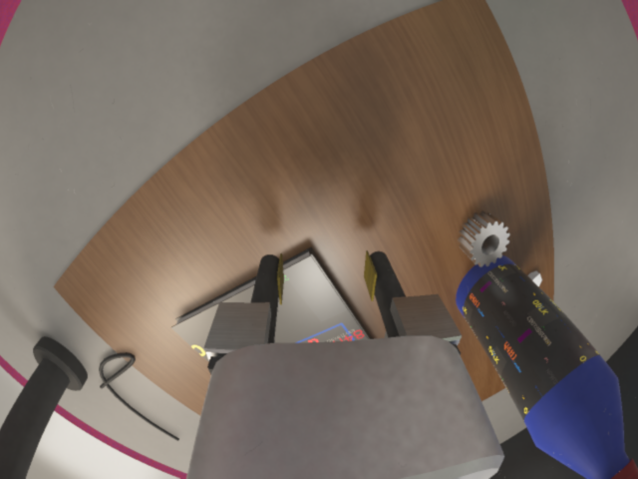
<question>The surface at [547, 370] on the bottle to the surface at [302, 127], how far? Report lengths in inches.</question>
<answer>Approximately 8 inches</answer>
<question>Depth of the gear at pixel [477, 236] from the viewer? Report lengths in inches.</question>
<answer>Approximately 6.9 inches</answer>
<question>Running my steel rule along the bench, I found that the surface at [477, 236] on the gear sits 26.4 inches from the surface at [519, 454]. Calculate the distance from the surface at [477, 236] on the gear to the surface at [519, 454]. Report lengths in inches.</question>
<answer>26.4 inches</answer>
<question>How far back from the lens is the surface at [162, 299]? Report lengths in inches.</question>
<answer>Approximately 8.2 inches</answer>
